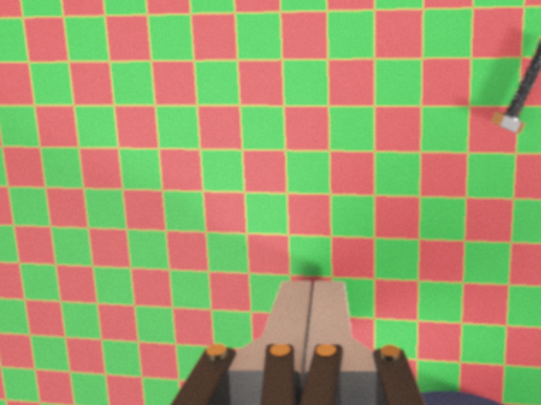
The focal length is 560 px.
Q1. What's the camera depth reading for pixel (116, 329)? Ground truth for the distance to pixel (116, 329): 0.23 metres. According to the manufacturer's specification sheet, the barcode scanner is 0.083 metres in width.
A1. 0.23 metres

